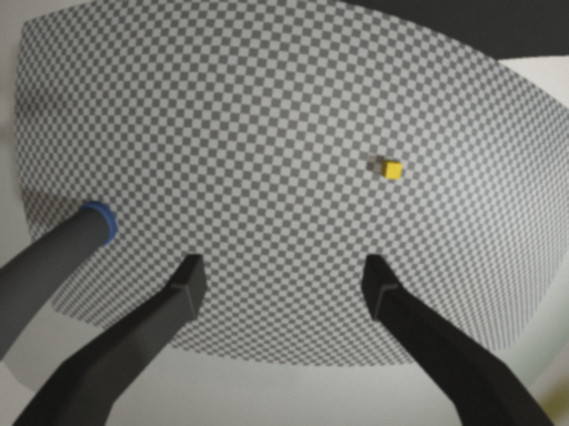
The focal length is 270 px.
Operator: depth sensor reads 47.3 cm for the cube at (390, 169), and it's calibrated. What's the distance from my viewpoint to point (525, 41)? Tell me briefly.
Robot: Depth: 64.5 cm.
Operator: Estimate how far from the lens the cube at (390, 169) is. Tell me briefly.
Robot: Depth: 47.3 cm.
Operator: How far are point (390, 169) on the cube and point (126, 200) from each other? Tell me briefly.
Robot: Straight line: 53.9 cm.
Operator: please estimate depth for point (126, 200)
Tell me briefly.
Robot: 52.2 cm from the camera.
